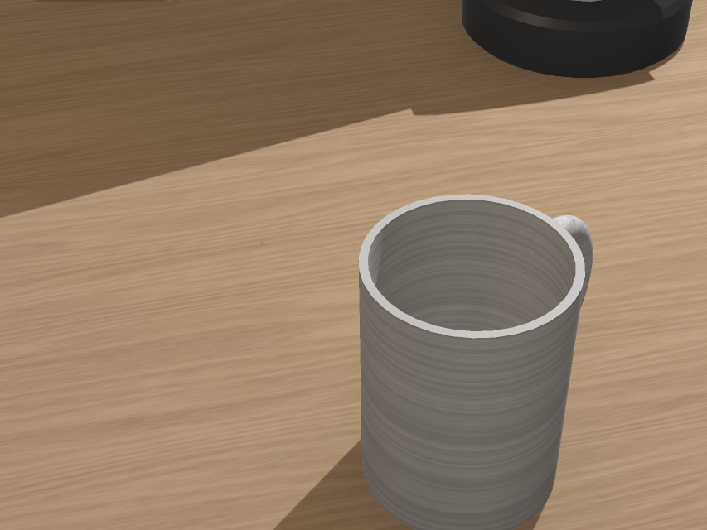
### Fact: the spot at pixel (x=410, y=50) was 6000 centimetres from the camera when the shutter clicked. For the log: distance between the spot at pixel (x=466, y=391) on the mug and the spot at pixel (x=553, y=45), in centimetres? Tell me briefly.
Looks like 32.8 centimetres.

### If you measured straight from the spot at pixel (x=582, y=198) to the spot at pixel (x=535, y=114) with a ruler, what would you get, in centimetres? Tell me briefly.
The distance is about 7.7 centimetres.

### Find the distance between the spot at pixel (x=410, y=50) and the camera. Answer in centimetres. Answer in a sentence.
It looks closer to 67.9 centimetres, so I'd double-check that 6000 centimetres.

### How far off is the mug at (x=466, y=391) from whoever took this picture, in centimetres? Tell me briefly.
It's roughly 36.2 centimetres from the lens.

